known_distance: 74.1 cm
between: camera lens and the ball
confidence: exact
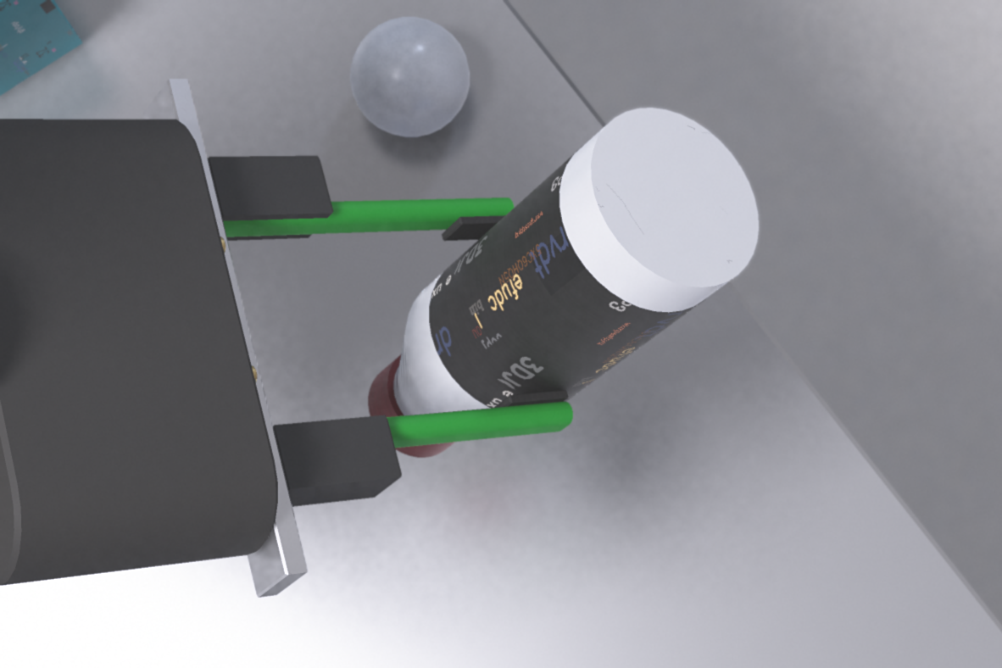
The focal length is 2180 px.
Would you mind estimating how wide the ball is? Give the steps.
Depth ≈ 74.1 cm (your figure)
Edge pixels: (350, 76), (469, 76)
Span in pixels = 469 - 350 = 119 px
Actual span = depth × span in pixels / focal length = 74.1 × 119 / 2180 = 4.0 cm
